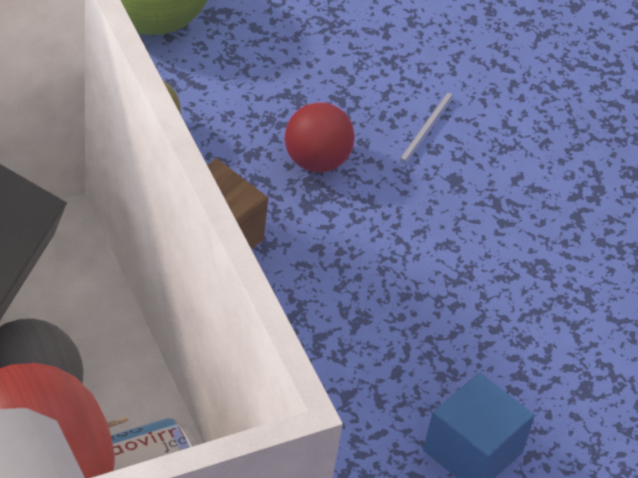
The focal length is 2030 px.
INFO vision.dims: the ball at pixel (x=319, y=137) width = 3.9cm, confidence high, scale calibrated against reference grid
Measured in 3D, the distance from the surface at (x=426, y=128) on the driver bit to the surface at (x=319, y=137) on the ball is 8.1cm.
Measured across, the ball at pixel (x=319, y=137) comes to 3.9cm.
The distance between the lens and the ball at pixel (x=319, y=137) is 113.8cm.
